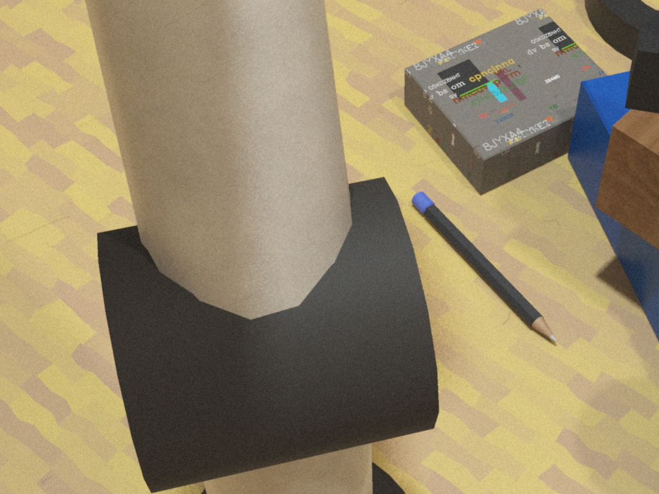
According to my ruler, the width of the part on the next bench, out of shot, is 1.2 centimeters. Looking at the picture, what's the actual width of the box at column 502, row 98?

9.5 centimeters

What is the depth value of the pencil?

61 centimeters

